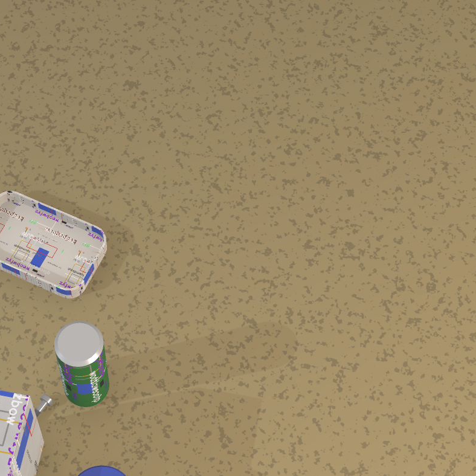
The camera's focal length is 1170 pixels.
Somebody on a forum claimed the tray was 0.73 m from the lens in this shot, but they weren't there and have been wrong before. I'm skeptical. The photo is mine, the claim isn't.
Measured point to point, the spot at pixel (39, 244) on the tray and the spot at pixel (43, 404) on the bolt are 0.21 m apart.
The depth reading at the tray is 1.46 m.
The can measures 0.05 m across.
